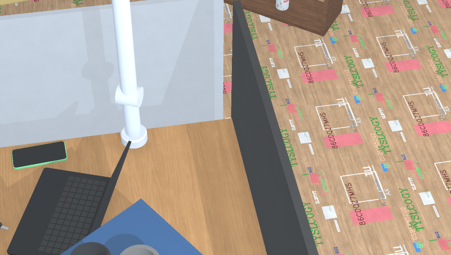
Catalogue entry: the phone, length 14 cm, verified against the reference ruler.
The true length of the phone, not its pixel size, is 14 cm.
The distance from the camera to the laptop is 205 cm.
